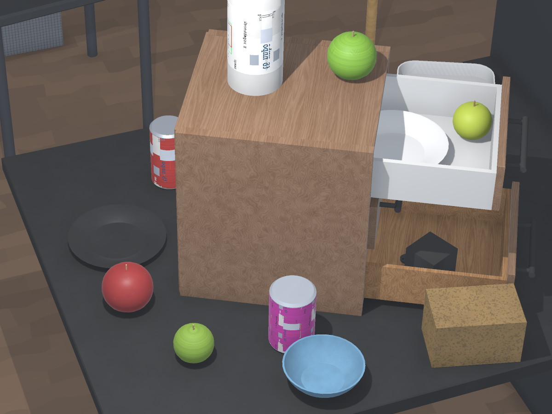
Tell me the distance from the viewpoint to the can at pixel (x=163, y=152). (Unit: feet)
That's 9 feet.

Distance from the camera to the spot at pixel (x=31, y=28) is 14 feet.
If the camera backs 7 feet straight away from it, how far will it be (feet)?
Going by the figure you gave, it's 21 feet.

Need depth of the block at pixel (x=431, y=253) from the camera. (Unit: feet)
It's 8.3 feet away.

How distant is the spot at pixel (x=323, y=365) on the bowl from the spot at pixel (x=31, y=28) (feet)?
I get 6.9 feet.

